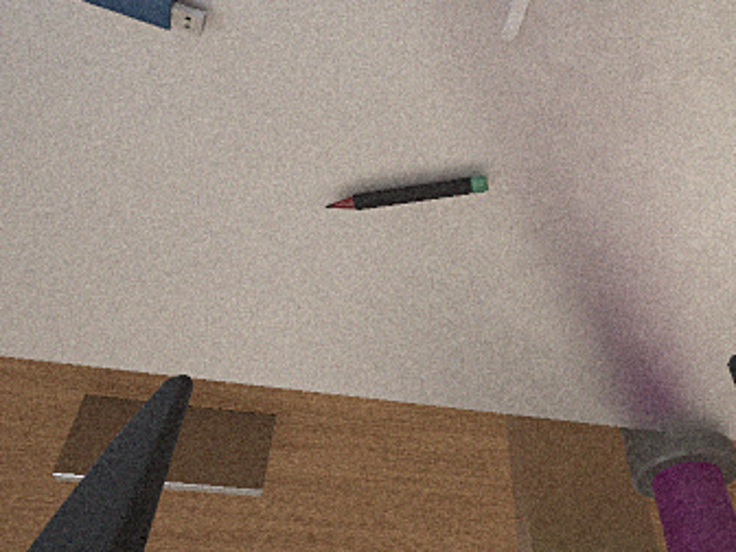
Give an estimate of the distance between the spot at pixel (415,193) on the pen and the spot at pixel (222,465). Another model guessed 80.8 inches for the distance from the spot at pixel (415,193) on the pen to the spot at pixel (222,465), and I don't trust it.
Approx. 70 inches.
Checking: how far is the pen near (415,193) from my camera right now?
Approx. 13.4 inches.
